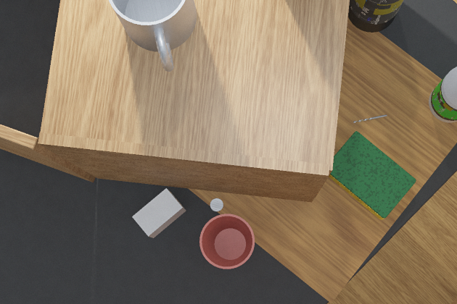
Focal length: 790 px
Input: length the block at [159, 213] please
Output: about 0.064 metres
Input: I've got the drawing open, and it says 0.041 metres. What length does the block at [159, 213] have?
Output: 0.041 metres
